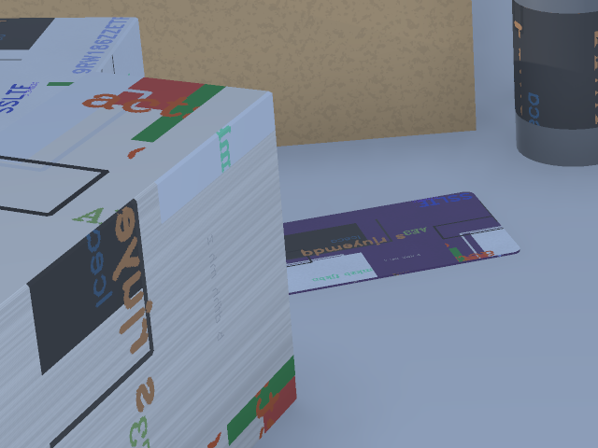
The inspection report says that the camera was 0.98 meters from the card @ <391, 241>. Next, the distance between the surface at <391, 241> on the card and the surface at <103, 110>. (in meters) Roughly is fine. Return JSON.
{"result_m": 0.24}

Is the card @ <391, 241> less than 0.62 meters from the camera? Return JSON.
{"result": false}

